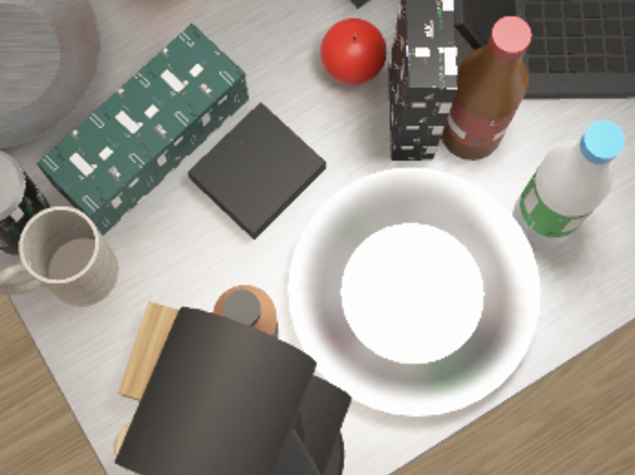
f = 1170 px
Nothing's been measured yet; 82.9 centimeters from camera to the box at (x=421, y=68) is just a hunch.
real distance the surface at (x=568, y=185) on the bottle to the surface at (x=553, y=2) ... 27.7 centimeters.
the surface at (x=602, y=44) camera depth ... 113 centimeters.
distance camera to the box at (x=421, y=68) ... 93.1 centimeters.
